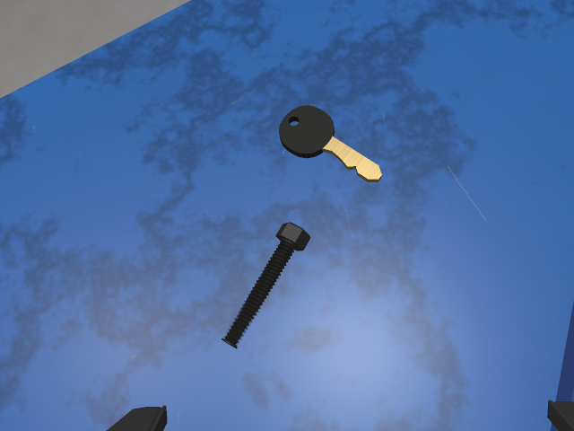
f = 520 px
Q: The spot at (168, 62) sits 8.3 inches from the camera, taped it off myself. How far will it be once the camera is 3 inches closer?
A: 5.3 inches
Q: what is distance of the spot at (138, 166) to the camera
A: 7.6 inches
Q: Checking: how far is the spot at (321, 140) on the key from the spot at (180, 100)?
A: 2.3 inches
